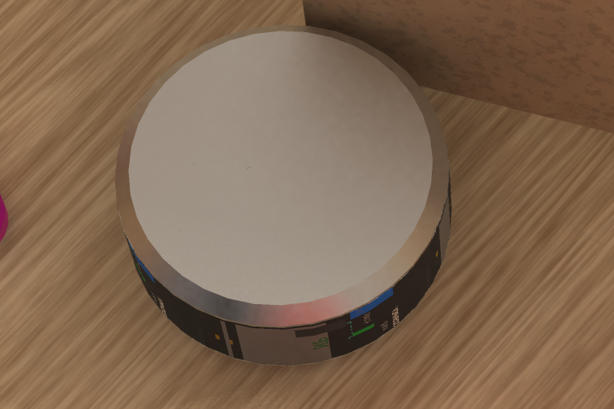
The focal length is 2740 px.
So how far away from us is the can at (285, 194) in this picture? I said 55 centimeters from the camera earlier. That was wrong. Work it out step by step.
True size ≈ 8.4 cm
Edges: (127, 240), (446, 149)
Apparent size = √((446 - 127)² + (240 - 149)²) = 332 px
Distance = focal length · true size / apparent size = 2740 · 8.4 / 332 = 69.3 cm
